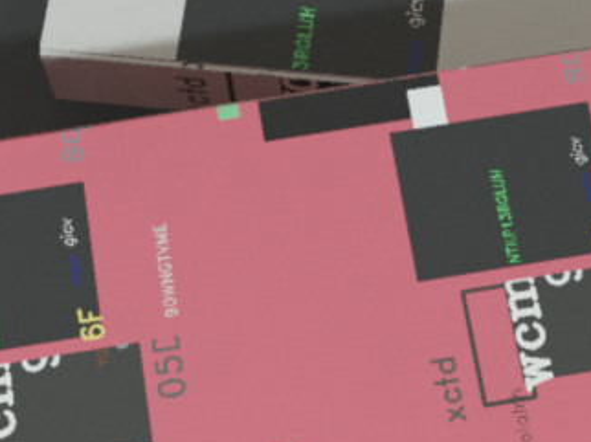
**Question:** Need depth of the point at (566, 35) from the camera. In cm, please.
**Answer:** 40.8 centimeters

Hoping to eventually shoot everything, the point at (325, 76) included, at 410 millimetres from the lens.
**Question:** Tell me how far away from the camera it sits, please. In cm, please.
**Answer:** 40.8 centimeters

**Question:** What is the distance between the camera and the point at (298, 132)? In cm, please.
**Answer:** 34.8 centimeters

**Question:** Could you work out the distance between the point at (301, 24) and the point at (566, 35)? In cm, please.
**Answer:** 5.4 centimeters

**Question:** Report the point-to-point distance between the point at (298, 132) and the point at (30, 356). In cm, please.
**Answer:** 5.9 centimeters

